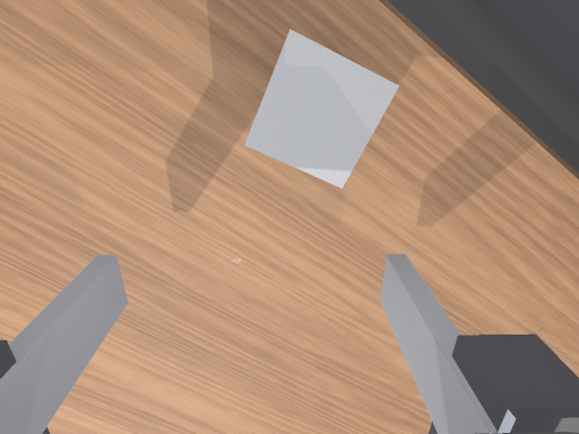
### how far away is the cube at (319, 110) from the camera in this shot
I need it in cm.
8.3 cm.

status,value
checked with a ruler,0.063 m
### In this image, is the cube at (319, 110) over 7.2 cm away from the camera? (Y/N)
N.

